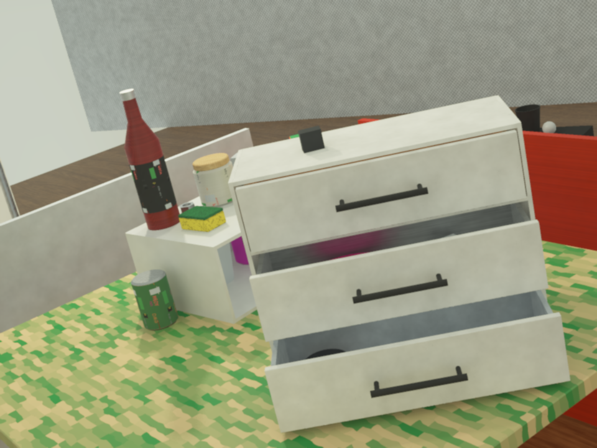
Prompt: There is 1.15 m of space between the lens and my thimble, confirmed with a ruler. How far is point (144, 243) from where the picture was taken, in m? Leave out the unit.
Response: 2.01

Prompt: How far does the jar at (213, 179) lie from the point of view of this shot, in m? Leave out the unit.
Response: 2.05

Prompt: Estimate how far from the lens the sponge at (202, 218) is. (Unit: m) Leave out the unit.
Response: 1.92

